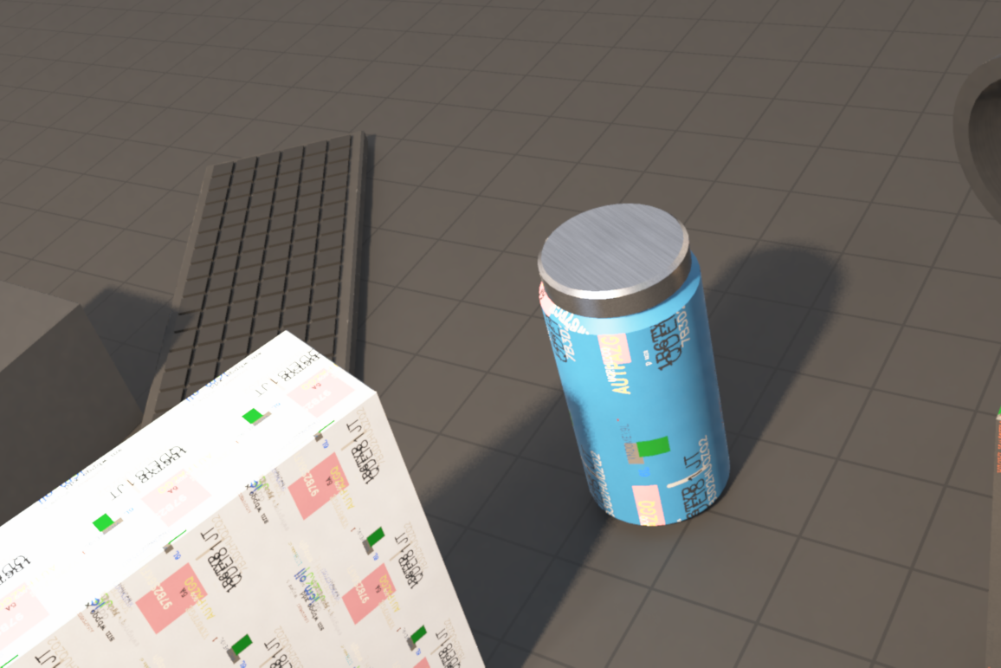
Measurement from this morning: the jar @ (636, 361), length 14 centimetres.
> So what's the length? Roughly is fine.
14 centimetres end to end.
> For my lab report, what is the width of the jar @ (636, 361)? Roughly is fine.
6 centimetres wide.
